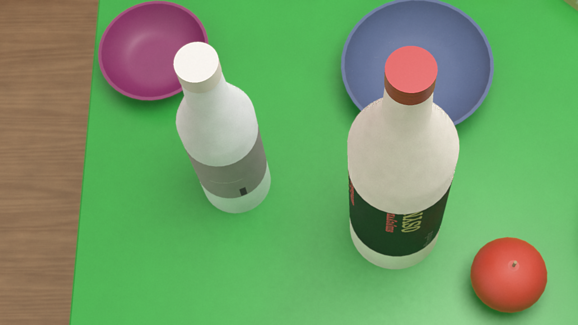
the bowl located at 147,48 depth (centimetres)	91.5
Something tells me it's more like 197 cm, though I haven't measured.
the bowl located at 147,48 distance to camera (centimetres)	91.5
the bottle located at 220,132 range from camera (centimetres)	70.9
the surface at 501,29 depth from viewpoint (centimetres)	90.2
